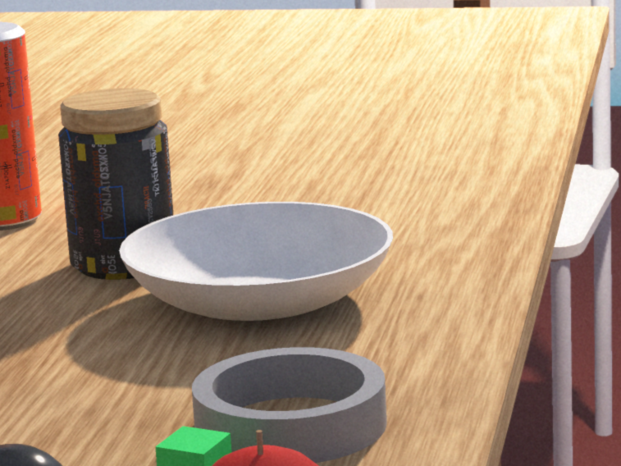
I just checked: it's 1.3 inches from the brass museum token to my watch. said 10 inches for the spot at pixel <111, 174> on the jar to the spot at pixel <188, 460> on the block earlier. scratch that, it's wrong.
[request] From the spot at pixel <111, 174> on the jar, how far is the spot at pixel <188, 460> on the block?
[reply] 13.1 inches
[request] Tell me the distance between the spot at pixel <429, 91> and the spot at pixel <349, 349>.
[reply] 24 inches
